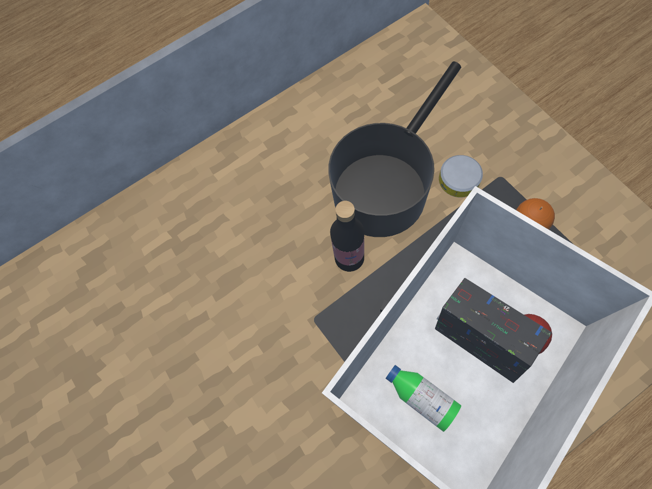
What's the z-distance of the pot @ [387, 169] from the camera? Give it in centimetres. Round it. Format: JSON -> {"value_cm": 105}
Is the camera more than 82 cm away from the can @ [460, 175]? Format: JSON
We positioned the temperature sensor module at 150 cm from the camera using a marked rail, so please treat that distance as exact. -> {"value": true}
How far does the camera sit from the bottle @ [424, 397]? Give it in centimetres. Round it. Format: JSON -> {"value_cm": 83}
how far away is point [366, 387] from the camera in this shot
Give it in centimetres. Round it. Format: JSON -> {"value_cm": 89}
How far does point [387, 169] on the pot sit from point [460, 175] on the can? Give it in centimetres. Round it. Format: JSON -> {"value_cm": 15}
